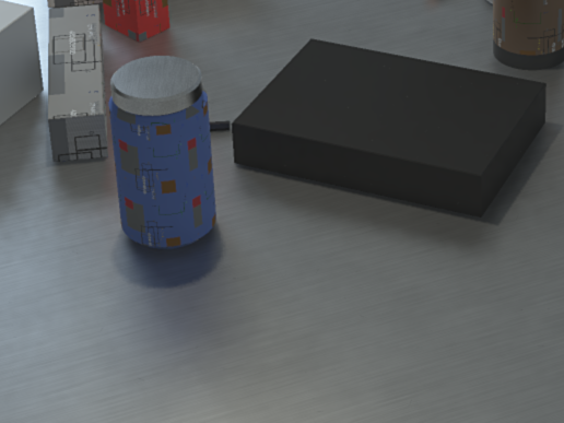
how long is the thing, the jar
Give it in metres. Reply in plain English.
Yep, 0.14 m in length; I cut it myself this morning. The true length of the jar, not its pixel size, is 0.14 m.
